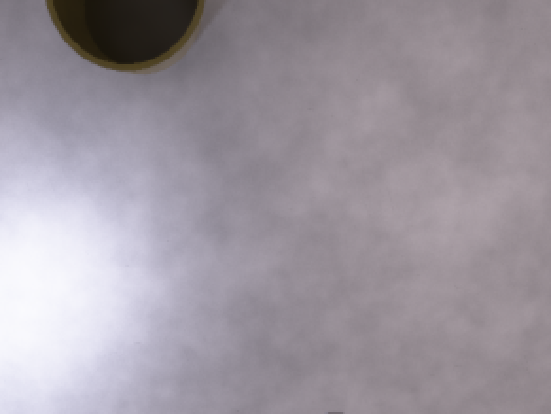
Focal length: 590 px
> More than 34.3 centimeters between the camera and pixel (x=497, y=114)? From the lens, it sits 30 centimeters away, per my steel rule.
no
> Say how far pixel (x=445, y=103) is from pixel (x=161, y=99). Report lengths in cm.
13.2
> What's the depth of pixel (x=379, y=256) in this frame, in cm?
30.6
